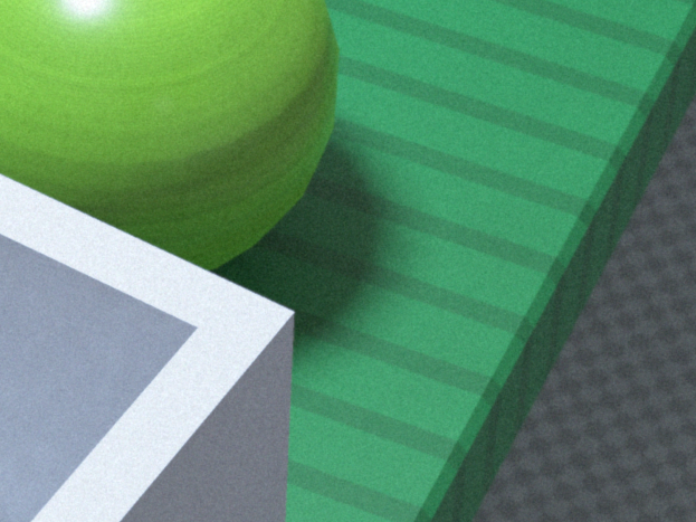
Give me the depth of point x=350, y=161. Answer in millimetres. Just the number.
575
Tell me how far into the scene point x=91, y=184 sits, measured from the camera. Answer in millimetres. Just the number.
510
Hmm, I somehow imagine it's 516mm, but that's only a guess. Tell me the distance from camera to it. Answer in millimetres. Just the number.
510
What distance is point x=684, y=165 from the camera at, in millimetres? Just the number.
1669
